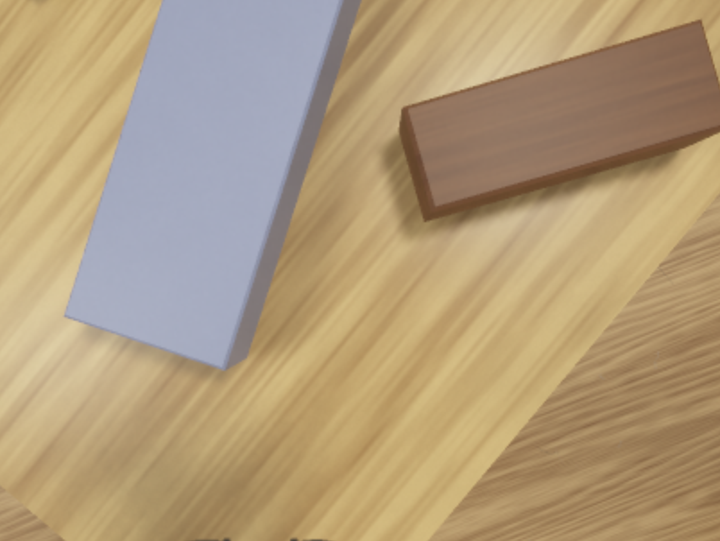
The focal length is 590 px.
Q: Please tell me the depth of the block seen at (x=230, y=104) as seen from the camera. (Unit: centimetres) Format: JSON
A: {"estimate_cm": 17}
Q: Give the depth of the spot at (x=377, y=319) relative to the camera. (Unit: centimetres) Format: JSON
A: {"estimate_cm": 20}
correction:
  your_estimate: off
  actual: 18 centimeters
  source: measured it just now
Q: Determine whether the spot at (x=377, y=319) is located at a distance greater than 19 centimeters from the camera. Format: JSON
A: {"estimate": false}
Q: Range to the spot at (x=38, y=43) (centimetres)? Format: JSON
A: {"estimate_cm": 18}
